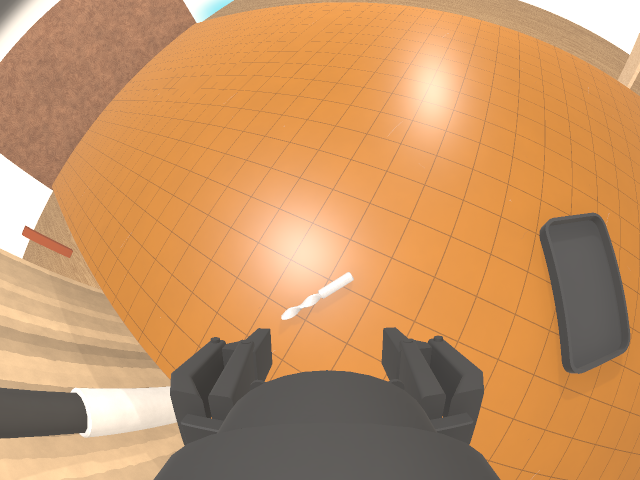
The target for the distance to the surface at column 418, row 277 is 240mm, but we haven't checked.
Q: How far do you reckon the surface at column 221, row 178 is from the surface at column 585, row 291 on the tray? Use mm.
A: 488 millimeters
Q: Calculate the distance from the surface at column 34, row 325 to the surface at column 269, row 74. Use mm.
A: 902 millimeters
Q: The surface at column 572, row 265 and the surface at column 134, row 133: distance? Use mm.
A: 848 millimeters
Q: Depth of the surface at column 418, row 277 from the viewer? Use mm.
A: 250 millimeters
